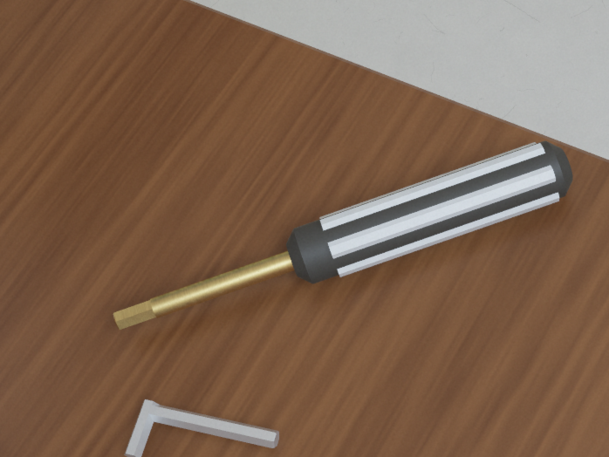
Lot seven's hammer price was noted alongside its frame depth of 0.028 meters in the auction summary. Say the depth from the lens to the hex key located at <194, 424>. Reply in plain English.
That's 0.275 meters.

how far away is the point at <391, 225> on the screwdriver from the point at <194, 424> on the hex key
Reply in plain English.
Somewhere around 0.067 meters.

